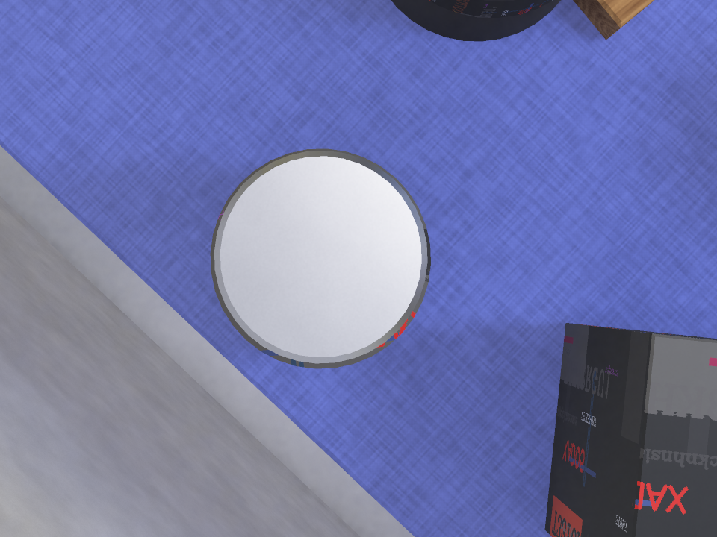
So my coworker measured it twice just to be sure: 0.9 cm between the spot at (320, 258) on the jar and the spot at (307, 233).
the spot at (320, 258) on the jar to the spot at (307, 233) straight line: 0.9 cm
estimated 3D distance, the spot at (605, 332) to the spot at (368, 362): 10.5 cm
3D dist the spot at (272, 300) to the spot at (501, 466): 15.9 cm
